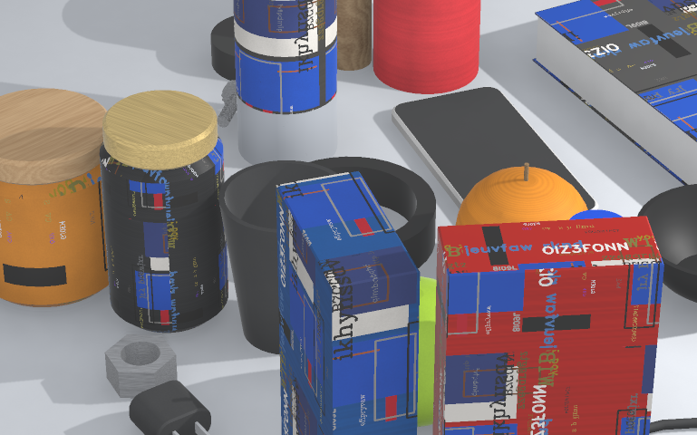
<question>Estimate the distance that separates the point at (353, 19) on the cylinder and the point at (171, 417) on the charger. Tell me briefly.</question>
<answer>Looks like 388 mm.</answer>
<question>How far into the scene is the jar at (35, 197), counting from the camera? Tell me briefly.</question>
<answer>Estimated at 1193 mm.</answer>
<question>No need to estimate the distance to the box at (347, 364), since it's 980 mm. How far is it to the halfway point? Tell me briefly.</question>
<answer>Going by the figure you gave, it's 490 mm.</answer>
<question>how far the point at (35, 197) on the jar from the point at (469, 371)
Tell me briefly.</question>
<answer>I get 314 mm.</answer>
